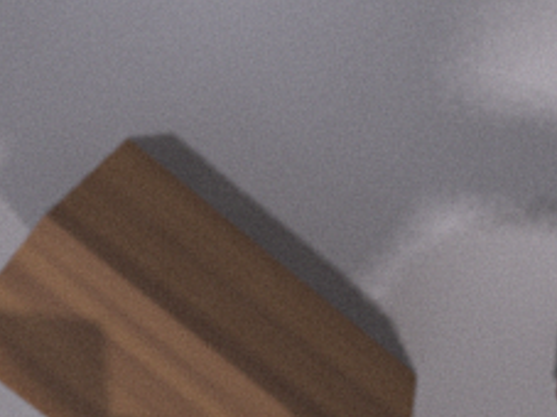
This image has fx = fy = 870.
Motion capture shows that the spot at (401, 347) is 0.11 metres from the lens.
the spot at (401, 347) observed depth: 0.11 metres
